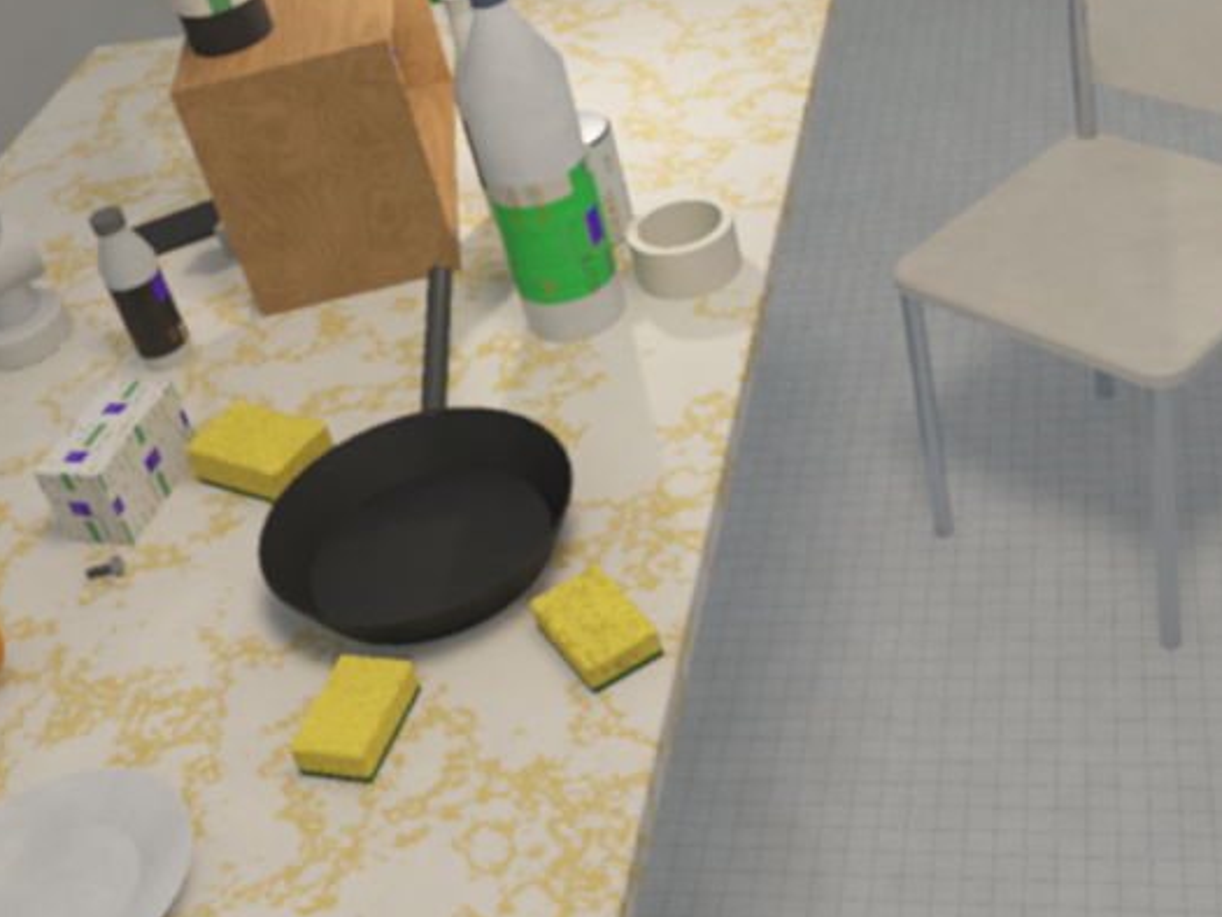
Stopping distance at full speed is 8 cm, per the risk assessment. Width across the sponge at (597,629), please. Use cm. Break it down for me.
Depth: about 118.5 cm
Opposite edges: (564, 656), (630, 601)
Size in the image = sqrt((630 - 564)^2 + (656 - 601)^2) = 86 px
Focal length: about 1780 px
Physical size = depth * size in the image / focal length = 118.5 * 86 / 1780 = 5.7 cm
